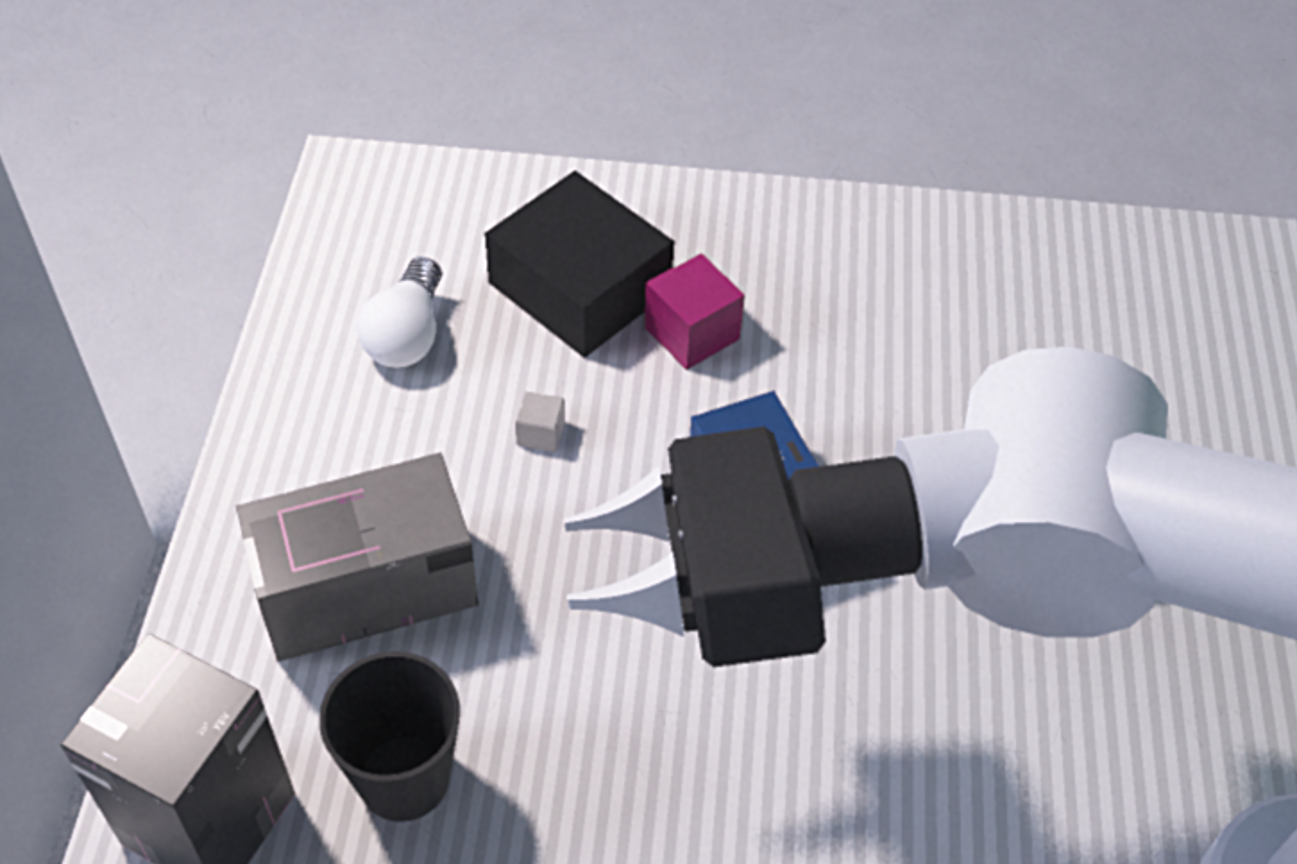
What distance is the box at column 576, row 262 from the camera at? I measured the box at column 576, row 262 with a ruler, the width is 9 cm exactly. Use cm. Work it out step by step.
True size = 9.0 cm, as given
Edges: (517, 211), (645, 312)
Size in pixels = sqrt((645 - 517)**2 + (312 - 211)**2) = 163 px
Focal length ~ 1580 px
Distance from the camera = focal length * true size / size in pixels = 1580 * 9.0 / 163 = 87.2 cm
